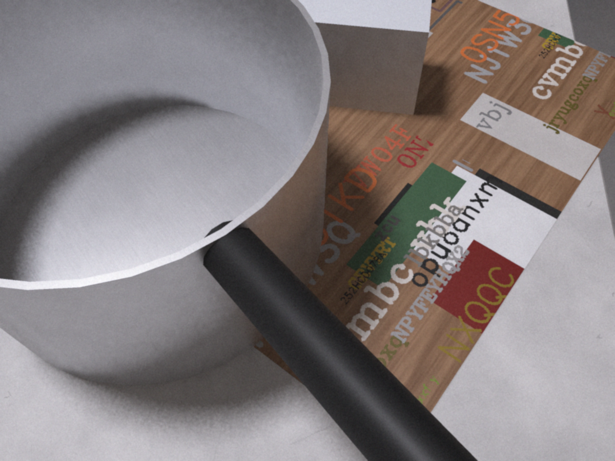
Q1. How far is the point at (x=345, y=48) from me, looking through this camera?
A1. Approx. 34.9 cm.

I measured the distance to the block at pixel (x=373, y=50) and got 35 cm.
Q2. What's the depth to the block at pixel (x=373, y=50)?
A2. 35 cm.

